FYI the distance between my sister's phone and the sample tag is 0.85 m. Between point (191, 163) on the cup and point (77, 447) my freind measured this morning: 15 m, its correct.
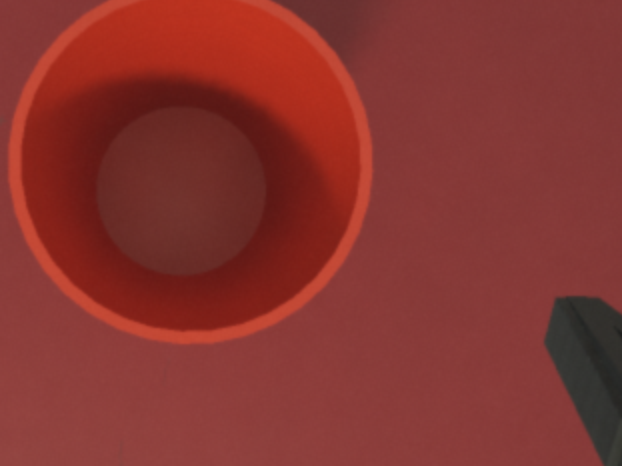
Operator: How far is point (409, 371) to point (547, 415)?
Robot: around 0.05 m
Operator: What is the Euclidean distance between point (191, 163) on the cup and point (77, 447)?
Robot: I think there's been a mix-up: it looks like 0.104 m, not 15 m.
